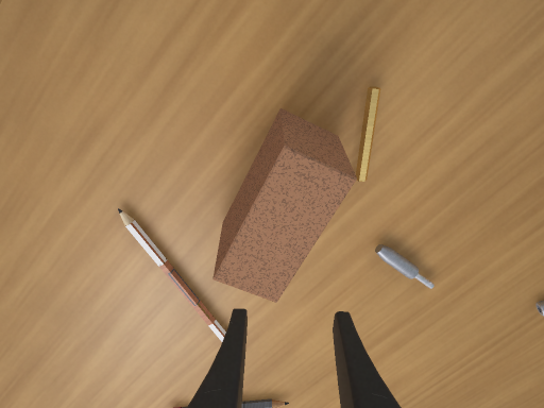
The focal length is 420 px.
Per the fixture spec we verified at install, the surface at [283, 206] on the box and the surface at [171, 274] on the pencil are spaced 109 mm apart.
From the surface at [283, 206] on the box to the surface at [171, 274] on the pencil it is 109 mm.
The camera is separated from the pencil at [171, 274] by 254 mm.
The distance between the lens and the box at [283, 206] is 178 mm.
